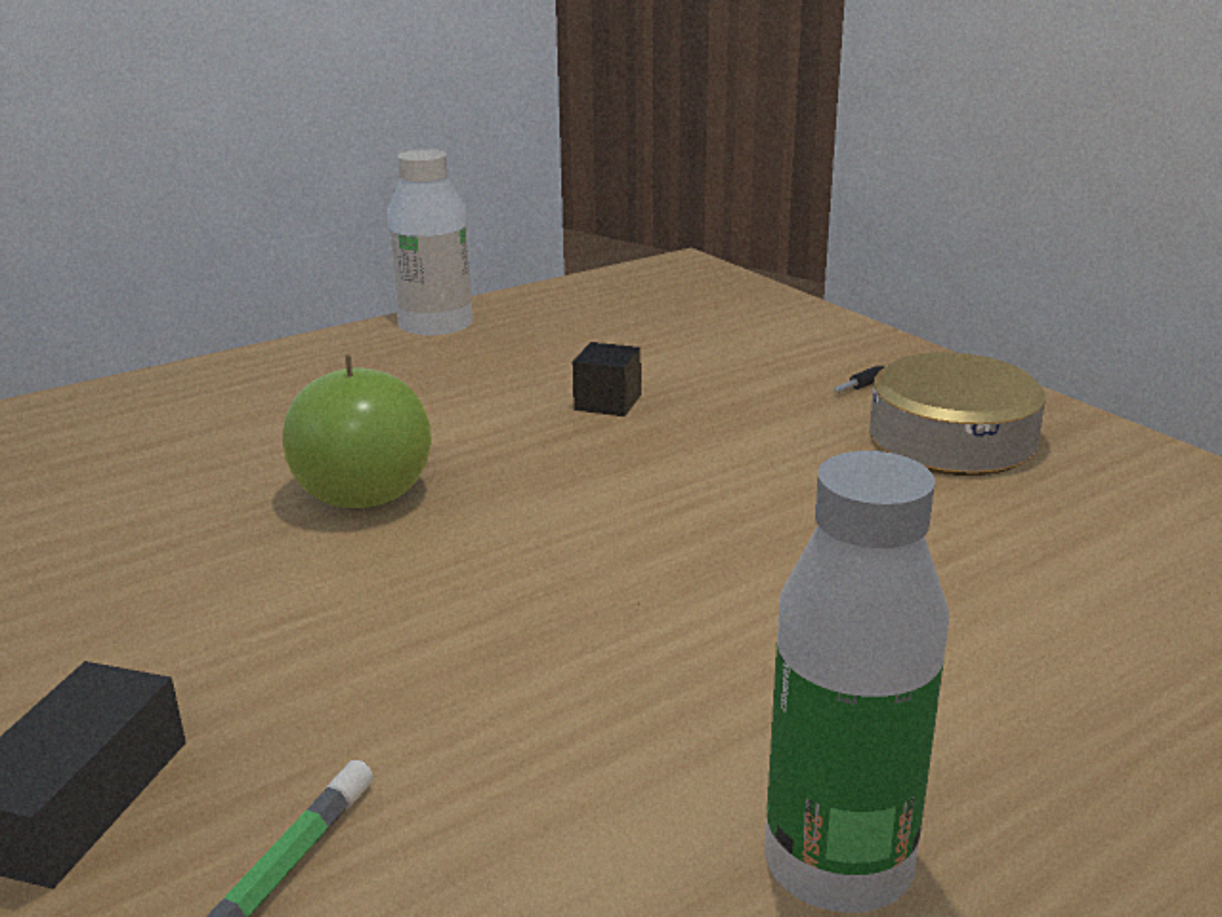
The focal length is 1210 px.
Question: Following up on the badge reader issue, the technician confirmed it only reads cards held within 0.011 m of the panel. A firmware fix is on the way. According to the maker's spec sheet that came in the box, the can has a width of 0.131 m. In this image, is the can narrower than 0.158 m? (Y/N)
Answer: Y

